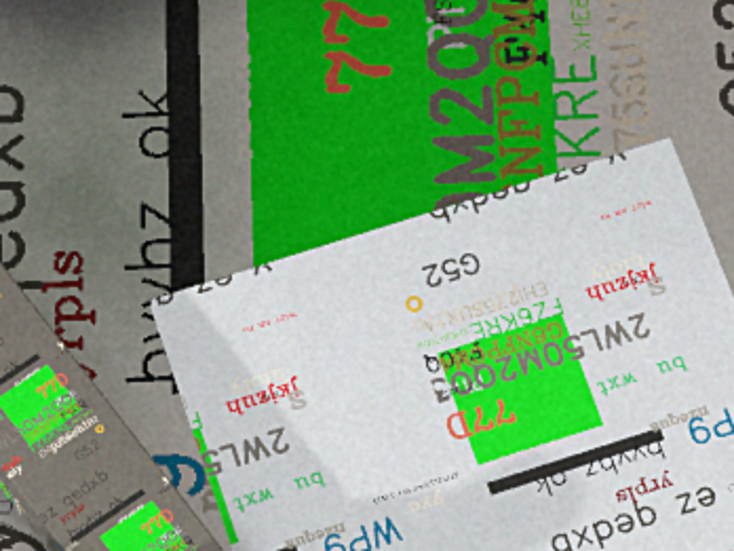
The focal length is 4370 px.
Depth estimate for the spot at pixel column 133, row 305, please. Around 5.4 ft.
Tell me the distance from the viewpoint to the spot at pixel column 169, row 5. Around 5.6 ft.
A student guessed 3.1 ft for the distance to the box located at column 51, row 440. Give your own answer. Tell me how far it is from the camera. Around 5.2 ft.
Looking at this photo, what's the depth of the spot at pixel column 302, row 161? Around 5.5 ft.
